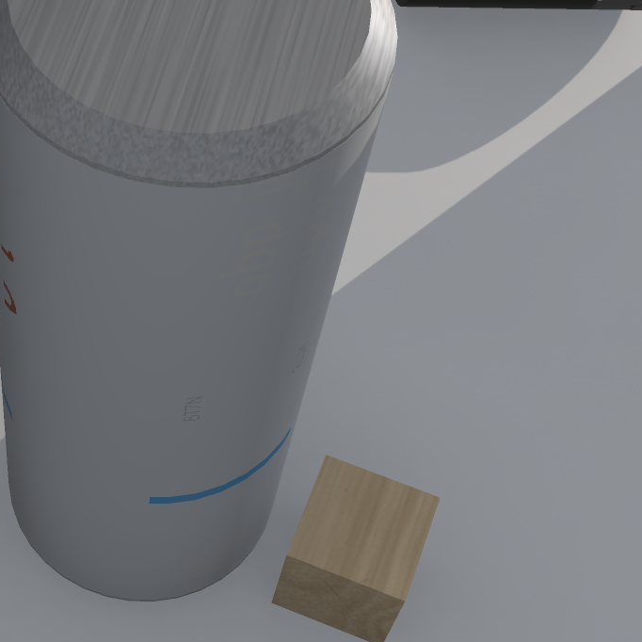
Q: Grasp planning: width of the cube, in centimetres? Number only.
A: 2.2
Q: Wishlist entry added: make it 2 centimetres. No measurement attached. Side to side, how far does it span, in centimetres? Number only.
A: 2.2
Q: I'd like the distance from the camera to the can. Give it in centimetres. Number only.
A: 18.1
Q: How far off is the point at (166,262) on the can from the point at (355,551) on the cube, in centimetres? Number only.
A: 10
